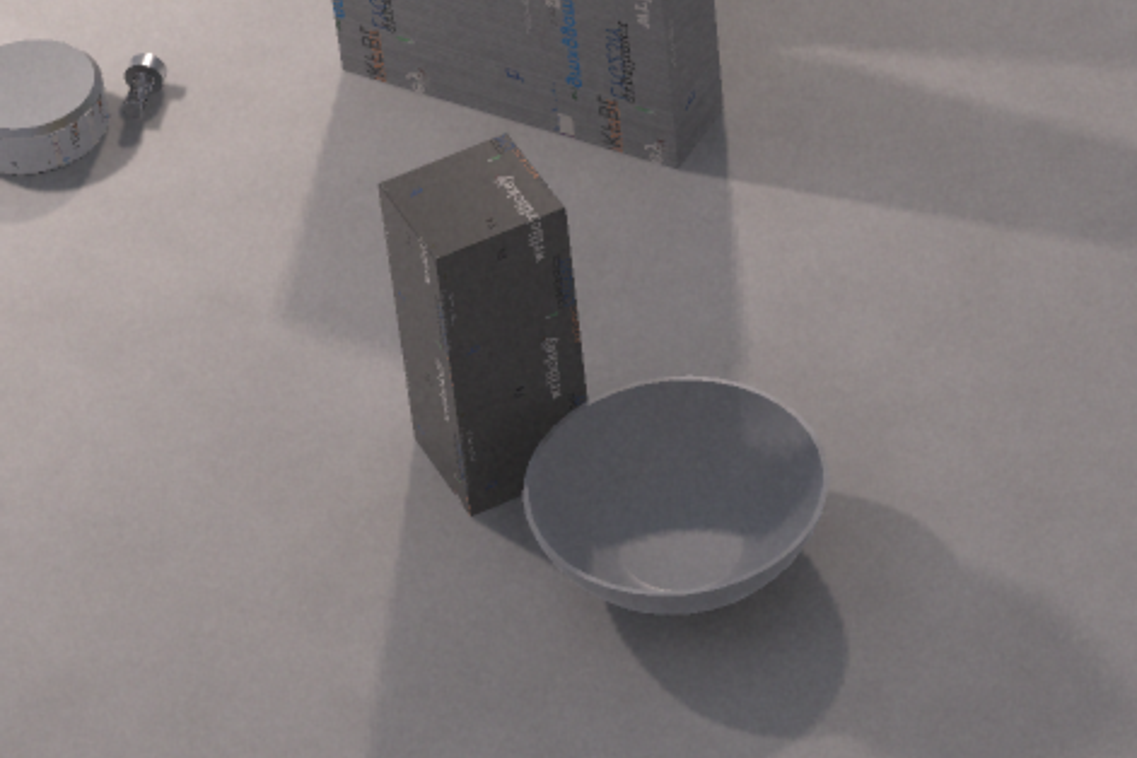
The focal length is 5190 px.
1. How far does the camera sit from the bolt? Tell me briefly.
Roughly 2.96 m.
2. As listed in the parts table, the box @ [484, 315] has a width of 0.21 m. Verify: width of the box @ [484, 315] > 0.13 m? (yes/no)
yes
